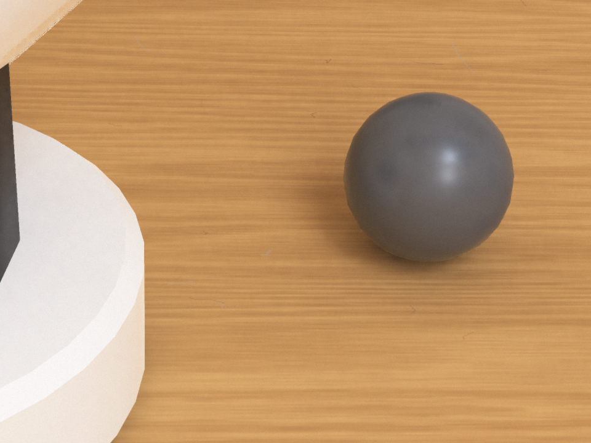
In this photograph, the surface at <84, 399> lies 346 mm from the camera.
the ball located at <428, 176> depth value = 409 mm.
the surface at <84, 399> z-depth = 346 mm.
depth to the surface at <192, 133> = 492 mm.
